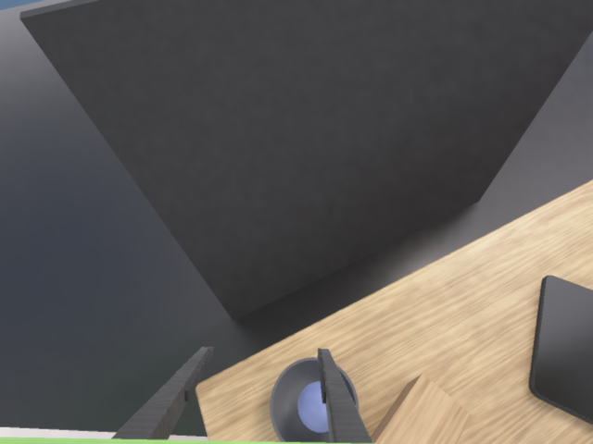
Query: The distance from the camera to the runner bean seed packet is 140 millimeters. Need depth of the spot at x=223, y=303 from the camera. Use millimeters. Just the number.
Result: 1030
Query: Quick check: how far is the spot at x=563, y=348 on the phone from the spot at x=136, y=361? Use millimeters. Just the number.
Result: 1198
